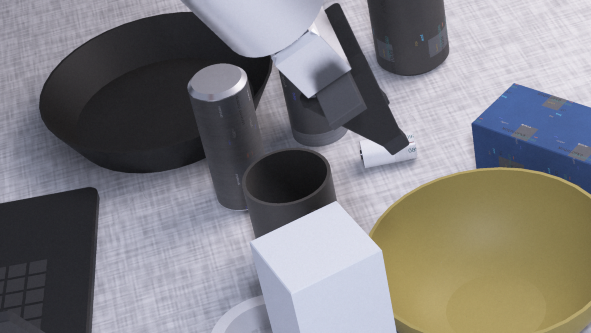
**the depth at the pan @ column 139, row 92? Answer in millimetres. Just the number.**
1408

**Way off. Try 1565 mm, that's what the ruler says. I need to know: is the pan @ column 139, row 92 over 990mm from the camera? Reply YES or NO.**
YES.

